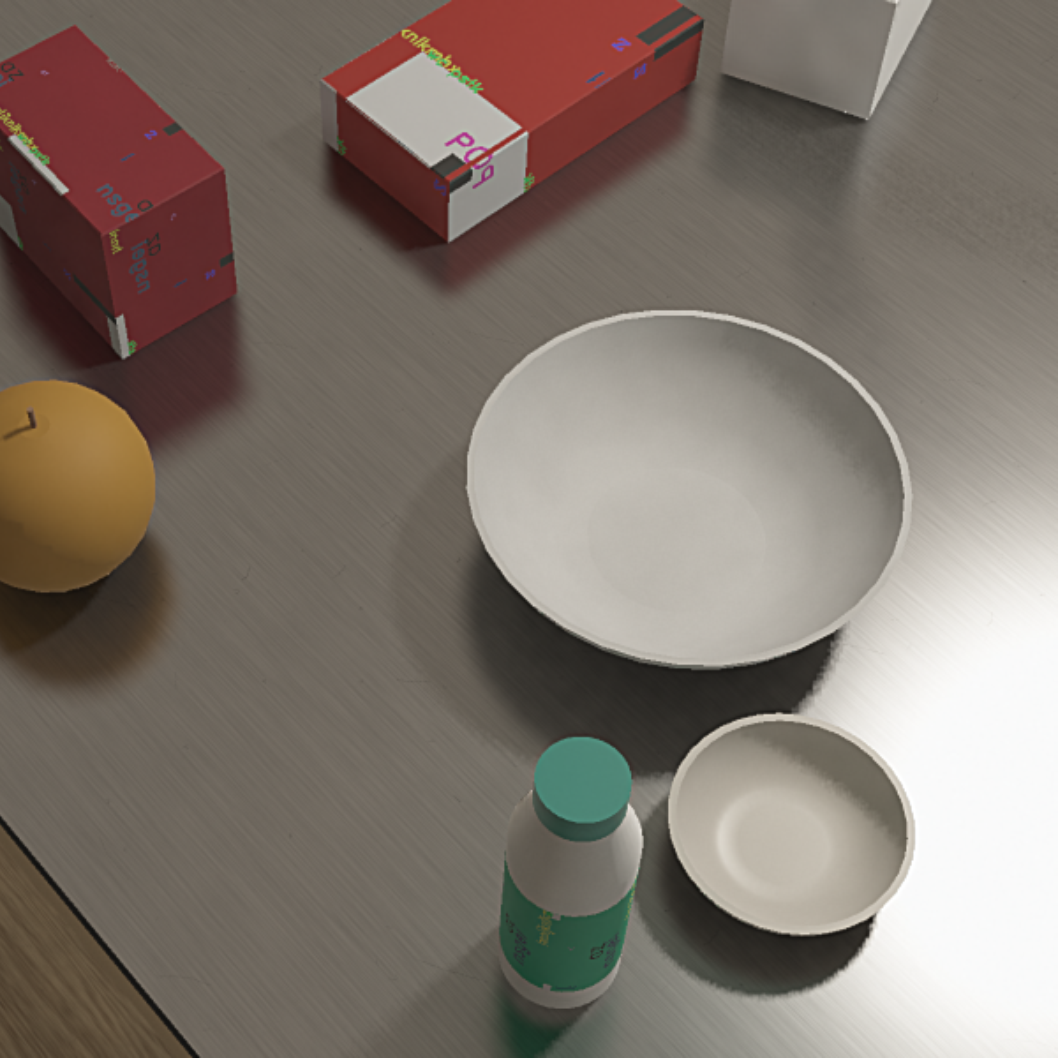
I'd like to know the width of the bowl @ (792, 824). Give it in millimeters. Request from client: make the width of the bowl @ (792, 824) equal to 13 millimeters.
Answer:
about 87 millimeters
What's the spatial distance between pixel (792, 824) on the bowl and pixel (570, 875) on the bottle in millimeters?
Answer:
about 148 millimeters
